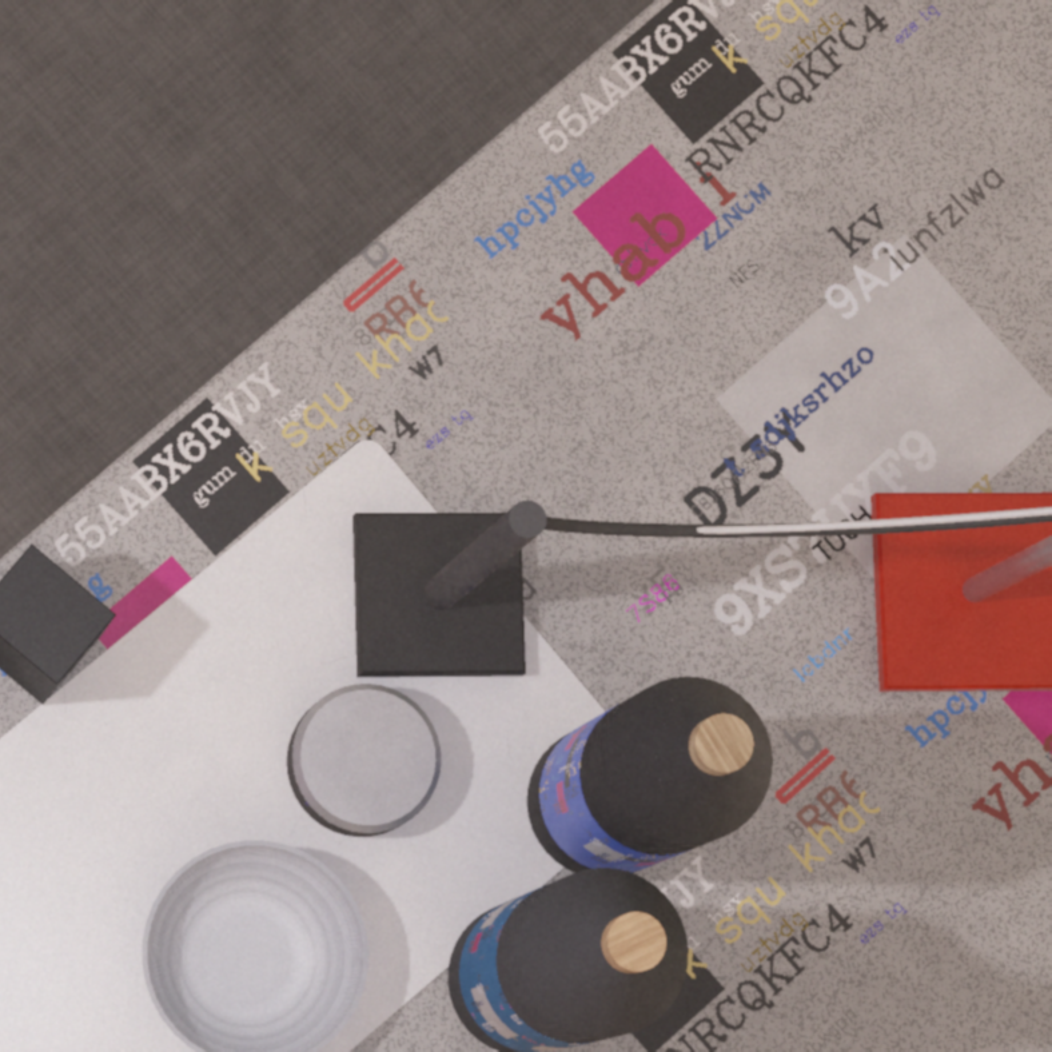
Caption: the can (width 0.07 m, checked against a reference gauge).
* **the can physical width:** 0.07 m
